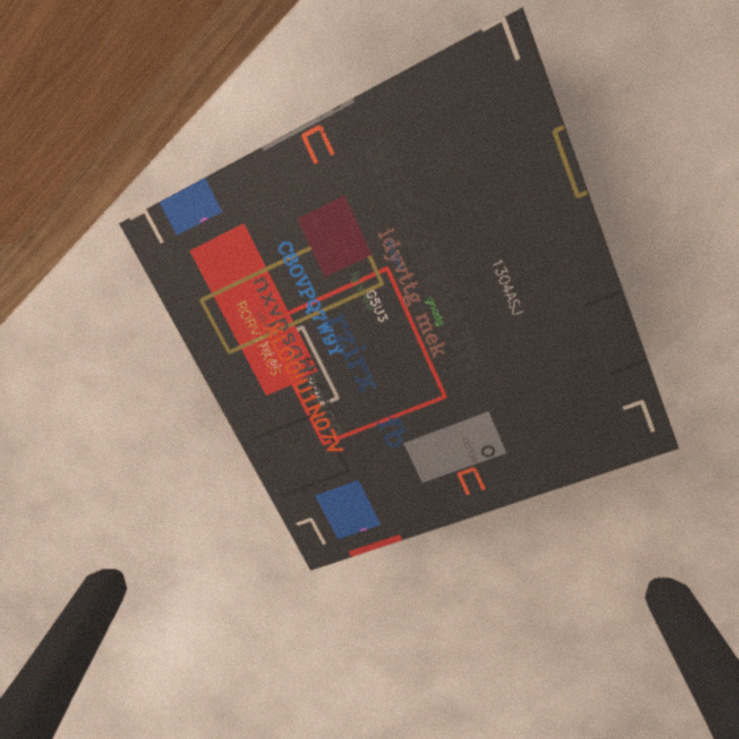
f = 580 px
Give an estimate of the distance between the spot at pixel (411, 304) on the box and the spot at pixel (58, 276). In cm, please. 26.1
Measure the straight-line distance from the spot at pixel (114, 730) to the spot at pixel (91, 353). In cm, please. 35.2
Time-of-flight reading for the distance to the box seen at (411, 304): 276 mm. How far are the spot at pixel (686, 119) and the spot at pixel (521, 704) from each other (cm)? 42.5
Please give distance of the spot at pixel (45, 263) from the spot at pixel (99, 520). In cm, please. 89.3
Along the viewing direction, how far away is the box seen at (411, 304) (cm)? 27.6
